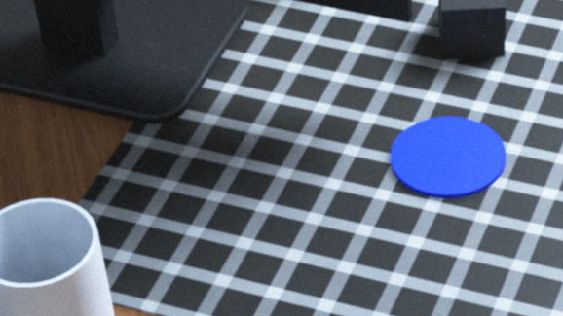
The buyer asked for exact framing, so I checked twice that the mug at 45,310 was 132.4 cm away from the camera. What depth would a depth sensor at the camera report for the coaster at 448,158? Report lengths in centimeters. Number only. 151.2
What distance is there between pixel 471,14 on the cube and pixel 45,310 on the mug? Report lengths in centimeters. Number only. 49.1
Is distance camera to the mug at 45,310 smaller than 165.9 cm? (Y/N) Y
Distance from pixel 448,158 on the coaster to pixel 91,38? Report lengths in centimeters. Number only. 35
